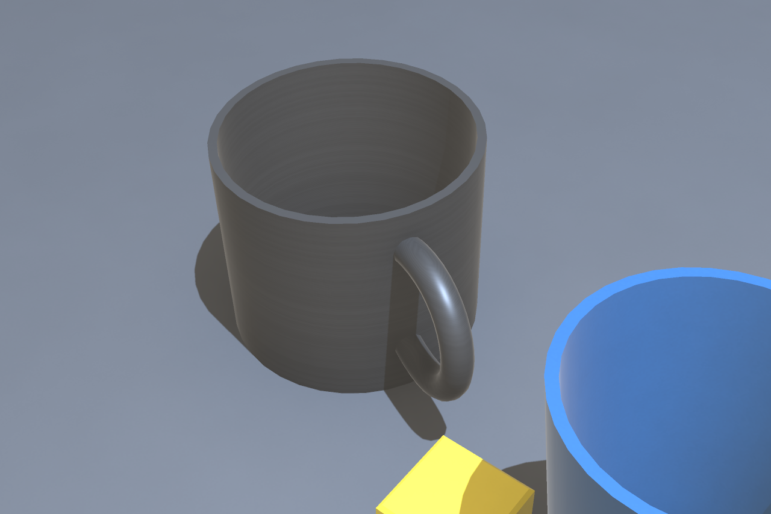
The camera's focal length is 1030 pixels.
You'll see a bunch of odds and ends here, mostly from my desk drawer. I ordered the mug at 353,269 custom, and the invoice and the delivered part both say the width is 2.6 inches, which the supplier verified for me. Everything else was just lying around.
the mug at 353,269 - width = 2.6 inches.
